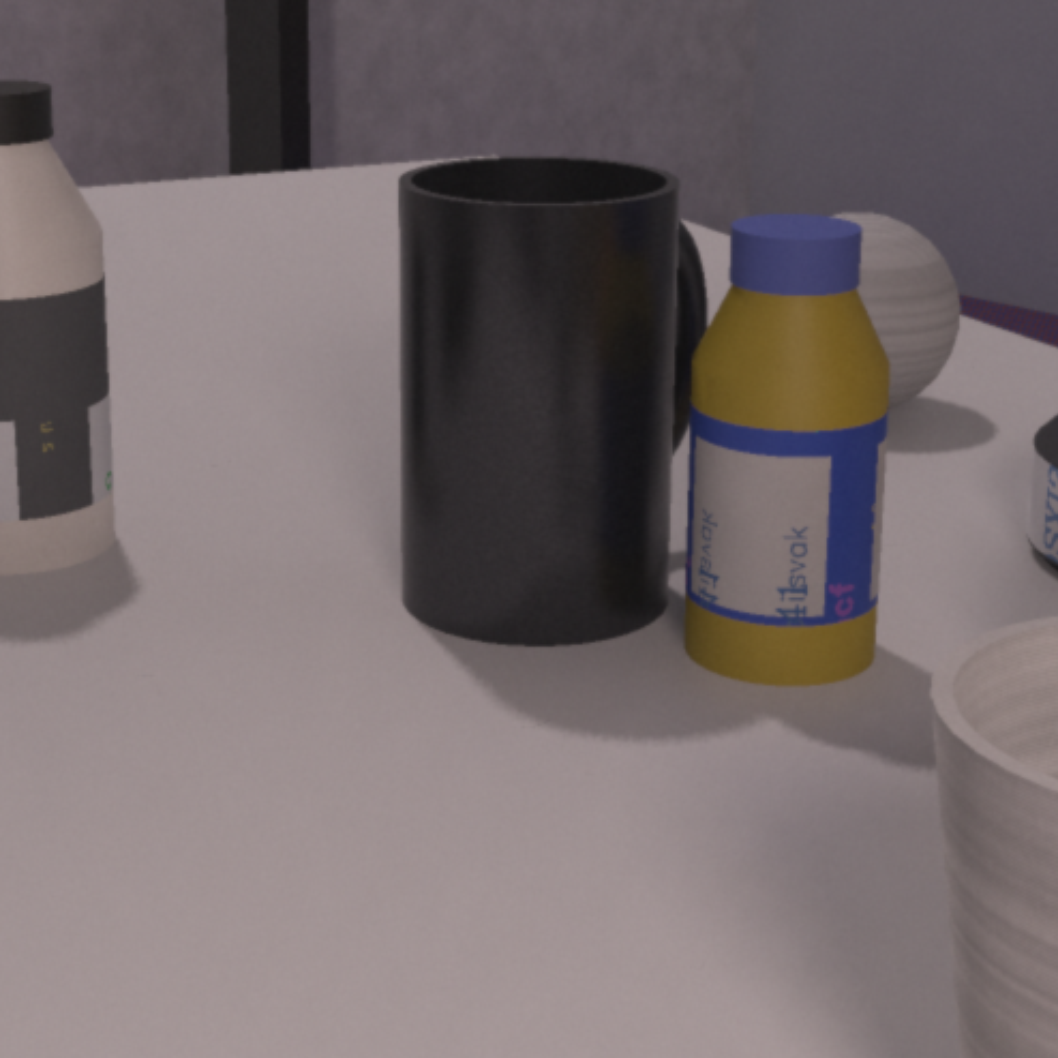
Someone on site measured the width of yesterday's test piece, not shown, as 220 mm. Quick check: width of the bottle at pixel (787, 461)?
45 mm
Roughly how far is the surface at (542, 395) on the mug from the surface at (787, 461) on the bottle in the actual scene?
60 mm
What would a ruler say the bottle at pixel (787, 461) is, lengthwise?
109 mm
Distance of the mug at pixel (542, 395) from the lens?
517 mm
